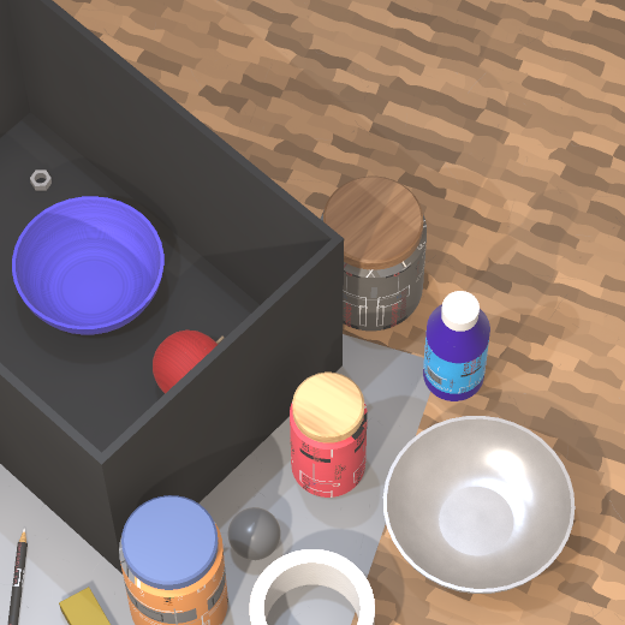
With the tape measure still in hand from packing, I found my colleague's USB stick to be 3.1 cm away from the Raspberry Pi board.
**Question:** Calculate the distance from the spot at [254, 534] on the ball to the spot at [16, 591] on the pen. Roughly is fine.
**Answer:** 20 cm

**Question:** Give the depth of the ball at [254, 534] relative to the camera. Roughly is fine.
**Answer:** 197 cm

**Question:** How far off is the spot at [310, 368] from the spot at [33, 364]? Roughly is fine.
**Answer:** 24 cm

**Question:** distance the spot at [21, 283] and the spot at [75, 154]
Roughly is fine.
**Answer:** 16 cm

